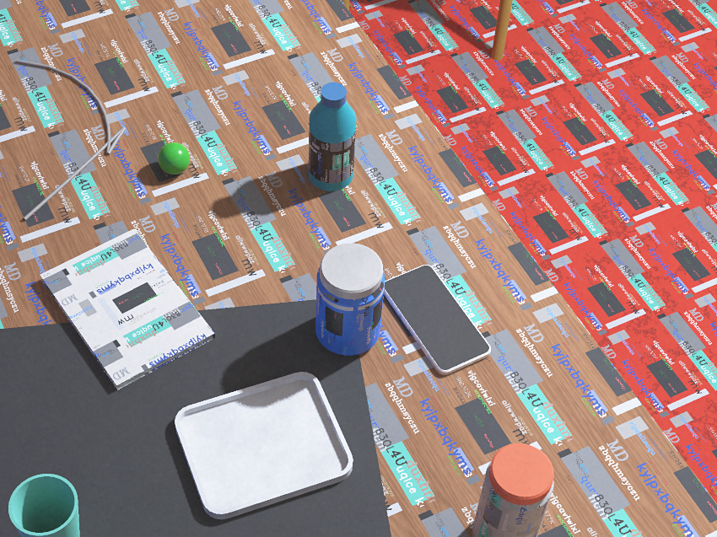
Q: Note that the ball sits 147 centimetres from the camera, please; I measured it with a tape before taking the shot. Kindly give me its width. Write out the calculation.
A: Depth ≈ 147.0 cm (your figure)
Edges: (158, 158), (189, 158)
Span in pixels = 189 - 158 = 31 px
Focal length ≈ 1300 px
Actual span = depth * span in pixels / focal length = 147.0 * 31 / 1300 = 3.5 cm
